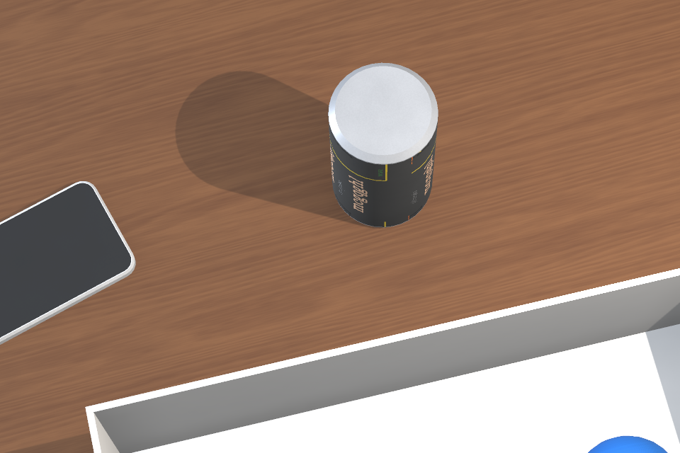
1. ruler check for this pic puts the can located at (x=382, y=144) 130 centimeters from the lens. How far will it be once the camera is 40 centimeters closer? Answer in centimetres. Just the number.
90
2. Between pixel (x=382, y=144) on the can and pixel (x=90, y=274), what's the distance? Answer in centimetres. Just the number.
27.9
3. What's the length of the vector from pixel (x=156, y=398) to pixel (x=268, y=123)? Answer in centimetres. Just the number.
31.4
